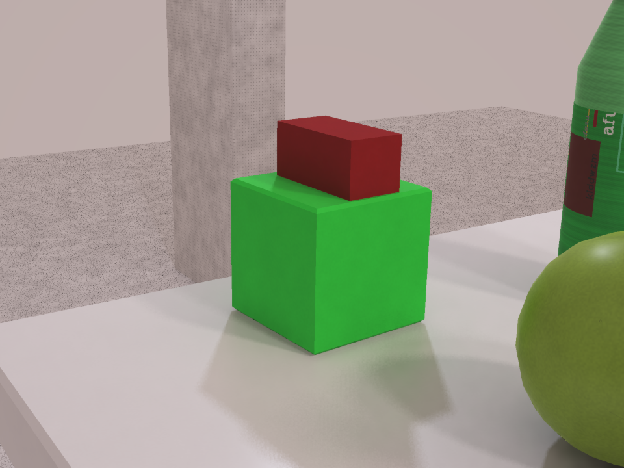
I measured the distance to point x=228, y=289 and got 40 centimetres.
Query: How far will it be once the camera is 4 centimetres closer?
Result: 36 centimetres
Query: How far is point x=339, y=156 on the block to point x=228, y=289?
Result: About 10.2 centimetres
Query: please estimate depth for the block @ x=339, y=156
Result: About 32.8 centimetres
